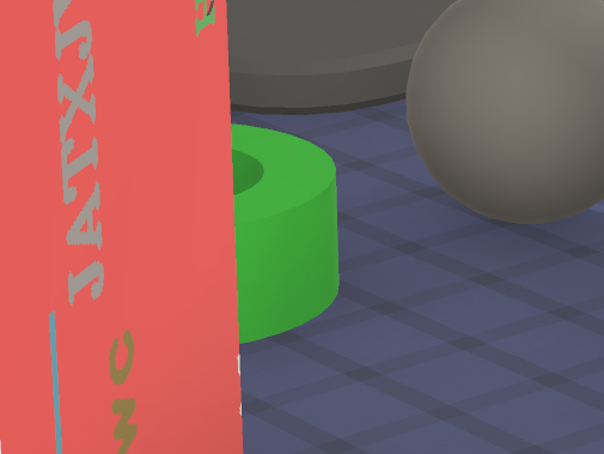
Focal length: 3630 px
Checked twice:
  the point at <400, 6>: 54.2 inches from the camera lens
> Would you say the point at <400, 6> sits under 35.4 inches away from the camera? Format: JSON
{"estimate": false}
